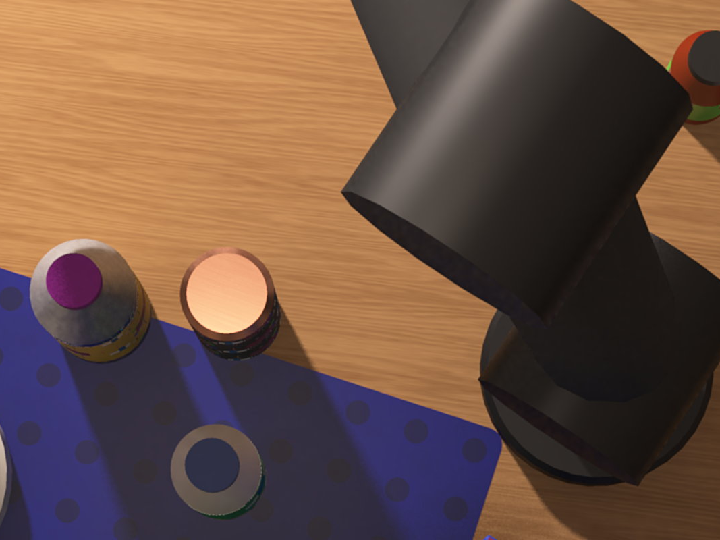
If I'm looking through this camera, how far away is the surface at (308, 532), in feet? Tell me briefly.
Depth: 6.1 feet.
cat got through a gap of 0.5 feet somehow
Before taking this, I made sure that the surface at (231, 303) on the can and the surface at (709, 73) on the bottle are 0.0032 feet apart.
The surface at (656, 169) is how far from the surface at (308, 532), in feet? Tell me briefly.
Close to 1 foot.
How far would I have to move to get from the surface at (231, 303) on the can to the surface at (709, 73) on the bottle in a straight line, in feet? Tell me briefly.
0.0032 feet can't be right. It looks like about 1 foot.
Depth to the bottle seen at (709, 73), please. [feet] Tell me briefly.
5.8 feet or so.
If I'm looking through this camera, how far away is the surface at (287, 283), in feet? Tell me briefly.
Somewhere near 6.1 feet.
